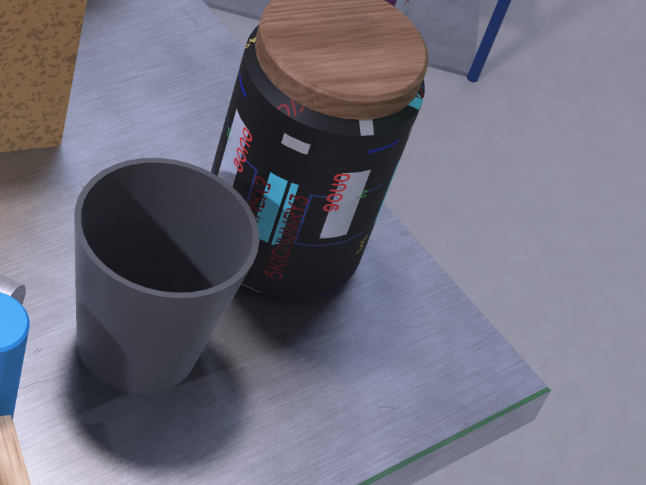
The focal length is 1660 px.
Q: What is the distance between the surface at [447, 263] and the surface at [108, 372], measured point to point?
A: about 1.215 m
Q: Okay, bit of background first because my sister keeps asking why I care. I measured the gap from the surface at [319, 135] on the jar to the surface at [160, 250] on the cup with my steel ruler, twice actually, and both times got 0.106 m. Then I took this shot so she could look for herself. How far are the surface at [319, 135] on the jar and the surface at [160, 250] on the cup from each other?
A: 0.106 m
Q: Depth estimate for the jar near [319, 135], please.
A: about 0.777 m
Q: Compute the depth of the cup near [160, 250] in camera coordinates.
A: about 0.822 m
